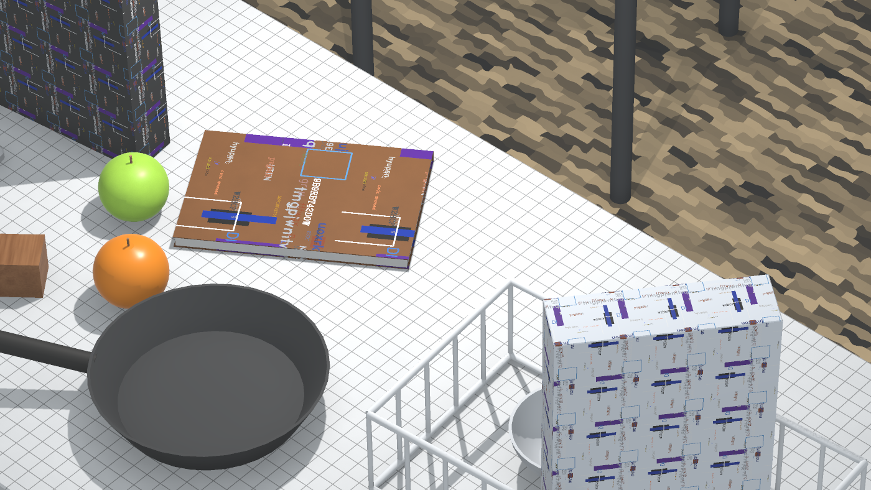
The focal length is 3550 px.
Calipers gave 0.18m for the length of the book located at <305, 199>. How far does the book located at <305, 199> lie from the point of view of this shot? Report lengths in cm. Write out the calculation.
Real size: about 18.0 cm (from the question)
Edge pixels: (187, 187), (421, 210)
Size in pixels = sqrt((421 - 187)^2 + (210 - 187)^2) = 235 px
Depth = focal length * real size / size in pixels = 3550 * 18.0 / 235 = 271.9 cm
